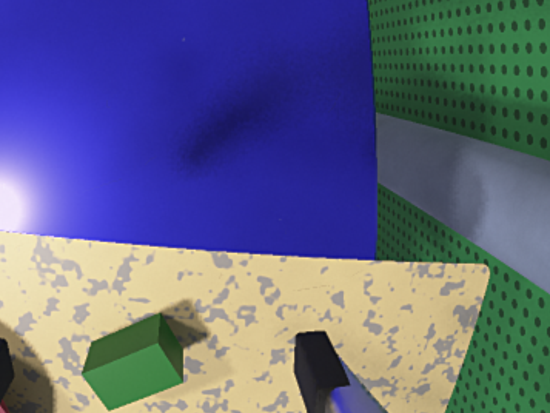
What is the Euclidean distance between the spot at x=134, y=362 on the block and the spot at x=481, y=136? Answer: 49.5 cm
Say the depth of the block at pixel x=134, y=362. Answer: 22.5 cm
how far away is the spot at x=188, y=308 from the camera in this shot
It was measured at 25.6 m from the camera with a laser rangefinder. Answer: Roughly 25.6 cm. The 25.6 m figure must have the wrong number or unit.
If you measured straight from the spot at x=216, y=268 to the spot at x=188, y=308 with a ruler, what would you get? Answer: 2.7 cm
